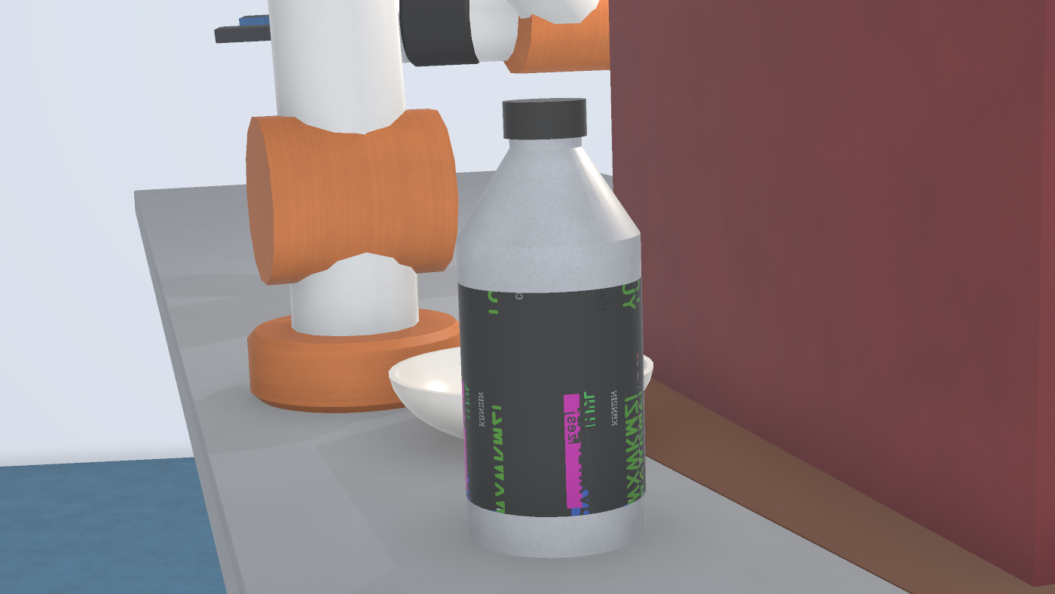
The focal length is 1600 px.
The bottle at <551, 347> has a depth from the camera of 552 millimetres.
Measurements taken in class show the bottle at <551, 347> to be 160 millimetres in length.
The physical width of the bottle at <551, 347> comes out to 65 millimetres.
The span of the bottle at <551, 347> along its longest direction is 160 millimetres.
